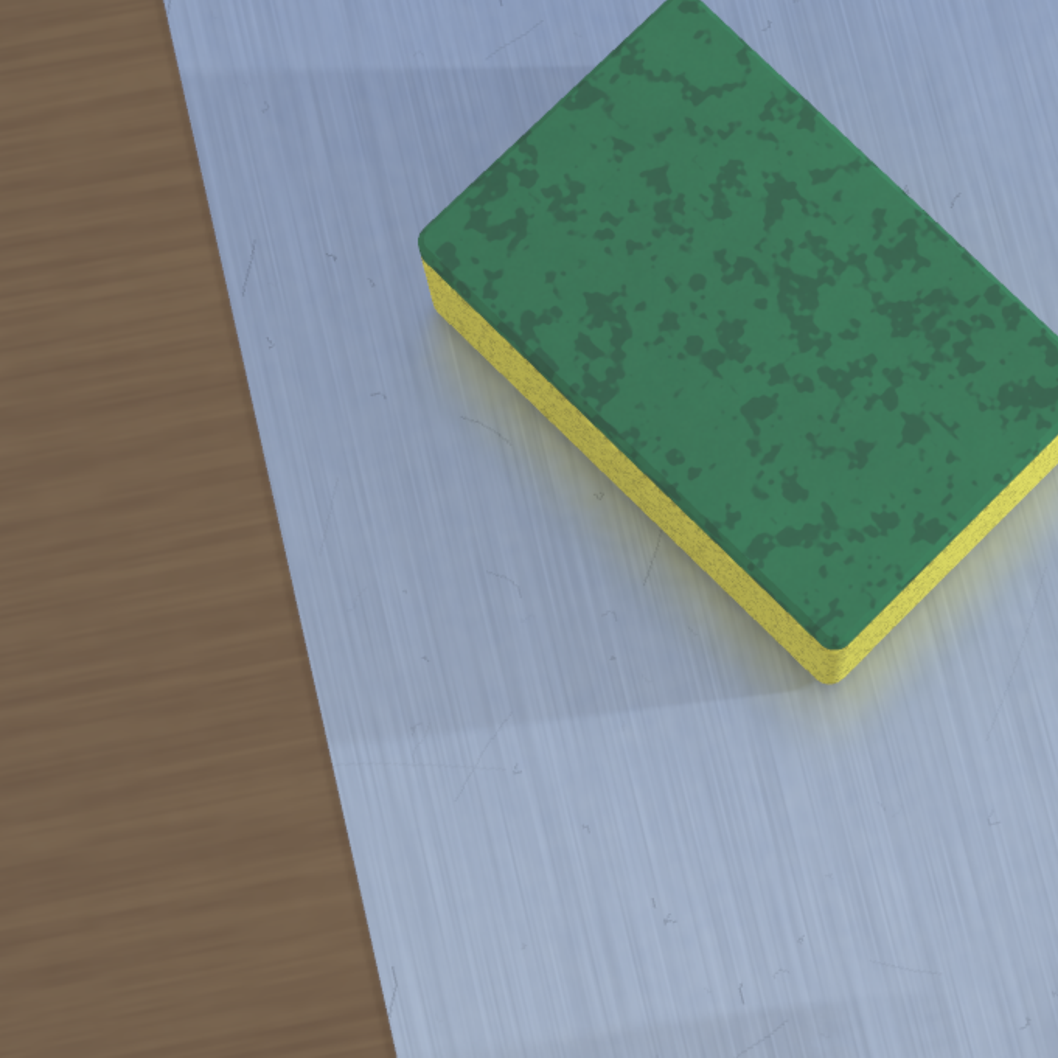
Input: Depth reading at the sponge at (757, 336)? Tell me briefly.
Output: Roughly 23.9 inches from the viewpoint.
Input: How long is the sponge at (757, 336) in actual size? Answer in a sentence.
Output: I make the sponge at (757, 336) about 3.8 inches.
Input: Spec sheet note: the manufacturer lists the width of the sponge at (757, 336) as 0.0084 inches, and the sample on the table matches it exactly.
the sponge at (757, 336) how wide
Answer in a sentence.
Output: It looks closer to 2.6 inches, so I'd double-check that 0.0084 inches.
